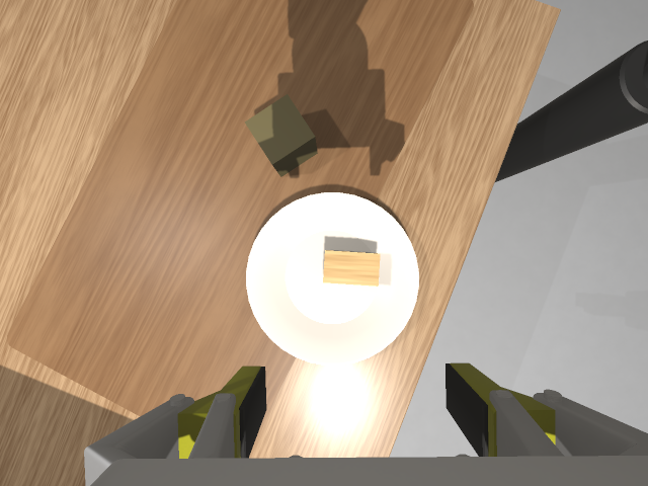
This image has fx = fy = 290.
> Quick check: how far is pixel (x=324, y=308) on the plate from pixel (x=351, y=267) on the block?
6.7 cm
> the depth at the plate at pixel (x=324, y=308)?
35.1 cm
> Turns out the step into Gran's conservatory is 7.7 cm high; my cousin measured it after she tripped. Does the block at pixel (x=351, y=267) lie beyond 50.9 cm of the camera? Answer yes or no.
no
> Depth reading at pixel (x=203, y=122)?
36.2 cm
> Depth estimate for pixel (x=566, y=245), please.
110.1 cm
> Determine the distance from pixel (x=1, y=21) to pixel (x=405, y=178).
56.1 cm
